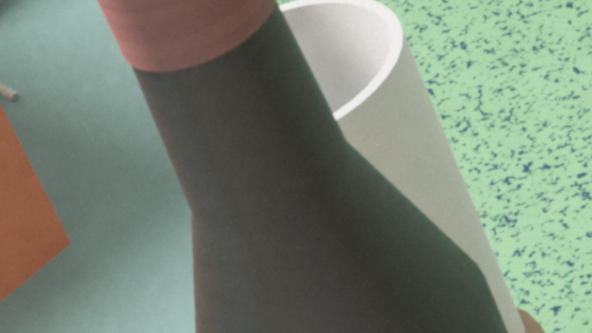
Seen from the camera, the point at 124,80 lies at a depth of 1.1 m.
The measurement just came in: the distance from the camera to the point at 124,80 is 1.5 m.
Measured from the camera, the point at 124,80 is 1.5 m away.
